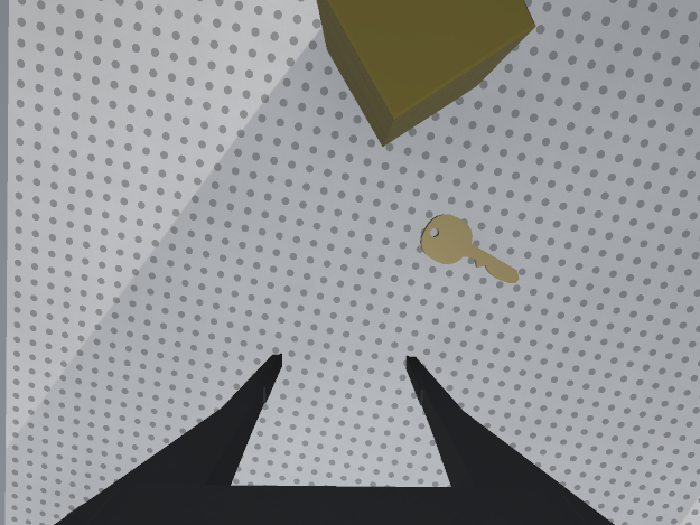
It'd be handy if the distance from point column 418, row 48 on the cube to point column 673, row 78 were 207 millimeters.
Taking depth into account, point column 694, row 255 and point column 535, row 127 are 95 millimeters apart.
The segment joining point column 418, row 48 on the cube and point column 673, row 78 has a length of 122 millimeters.
